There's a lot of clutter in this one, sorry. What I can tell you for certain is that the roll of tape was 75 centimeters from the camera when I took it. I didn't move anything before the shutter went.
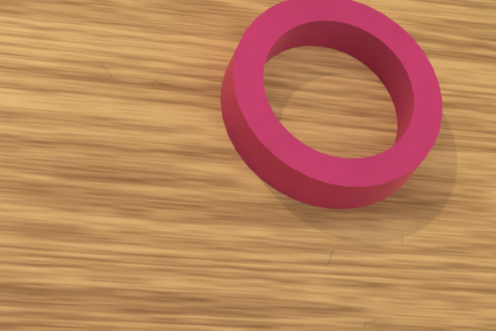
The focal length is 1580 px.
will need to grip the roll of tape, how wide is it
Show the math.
Depth ≈ 75.0 cm, as given
Opposite edges: (234, 54), (429, 151)
Span in pixels = sqrt((429 - 234)^2 + (151 - 54)^2) = 218 px
Physical span = depth * span in pixels / focal length = 75.0 * 218 / 1580 = 10.3 cm
